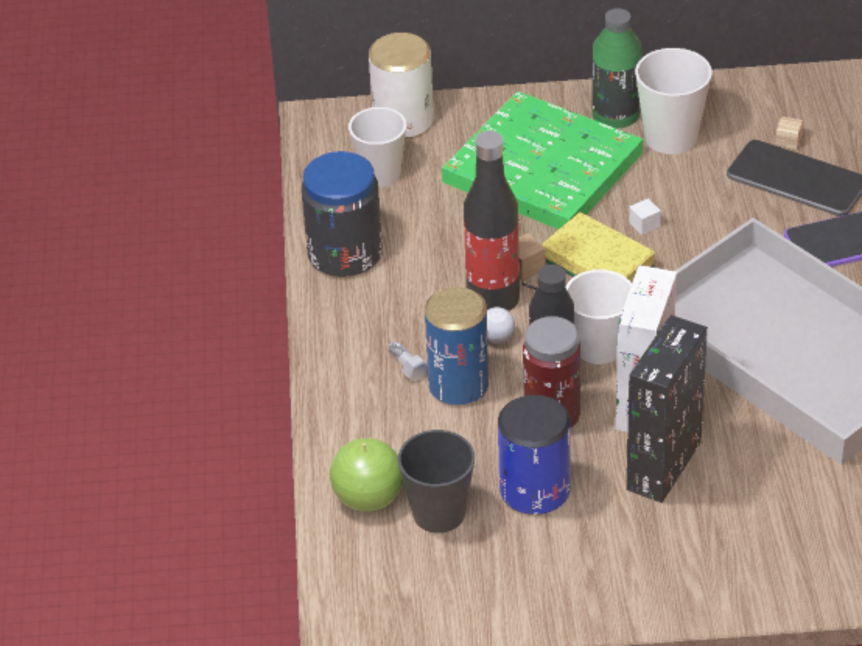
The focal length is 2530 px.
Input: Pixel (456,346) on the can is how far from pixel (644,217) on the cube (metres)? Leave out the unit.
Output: 0.35
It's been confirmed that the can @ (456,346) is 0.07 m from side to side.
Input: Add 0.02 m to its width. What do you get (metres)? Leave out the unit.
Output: 0.09
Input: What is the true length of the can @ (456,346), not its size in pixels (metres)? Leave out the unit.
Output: 0.14
